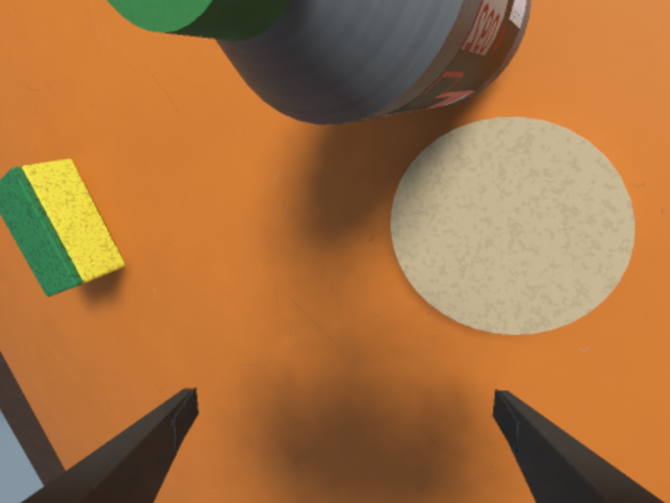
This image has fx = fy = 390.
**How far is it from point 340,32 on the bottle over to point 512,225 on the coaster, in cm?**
~11.4 centimeters

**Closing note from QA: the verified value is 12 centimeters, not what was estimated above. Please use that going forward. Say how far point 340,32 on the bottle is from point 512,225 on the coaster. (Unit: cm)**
12 centimeters

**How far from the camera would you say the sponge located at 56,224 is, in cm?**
~29 centimeters

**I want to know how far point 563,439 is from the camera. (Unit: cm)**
~10.1 centimeters

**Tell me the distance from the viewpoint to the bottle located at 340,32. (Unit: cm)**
~6.4 centimeters

